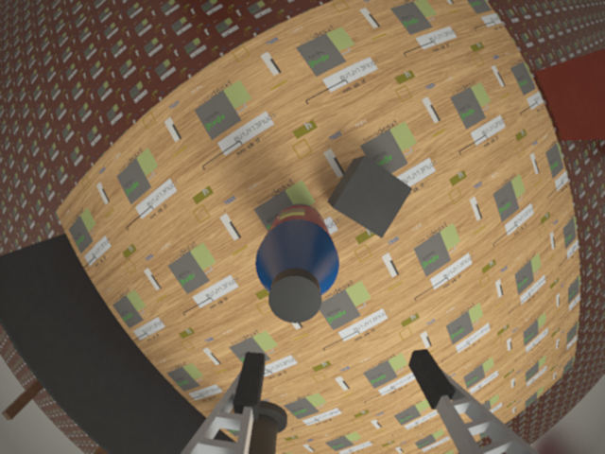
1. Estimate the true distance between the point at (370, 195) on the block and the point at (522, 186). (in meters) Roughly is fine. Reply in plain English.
That's roughly 0.29 meters.
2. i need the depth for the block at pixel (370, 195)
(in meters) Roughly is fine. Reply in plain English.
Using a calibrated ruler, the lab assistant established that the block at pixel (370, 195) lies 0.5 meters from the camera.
0.5 meters, as you mentioned.
